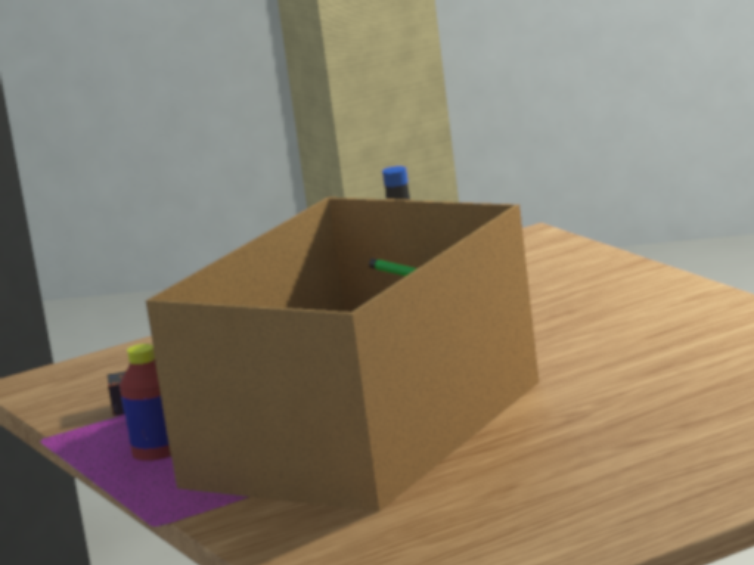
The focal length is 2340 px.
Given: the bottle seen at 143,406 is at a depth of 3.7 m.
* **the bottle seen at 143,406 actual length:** 0.2 m
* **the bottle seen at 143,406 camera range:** 3.7 m
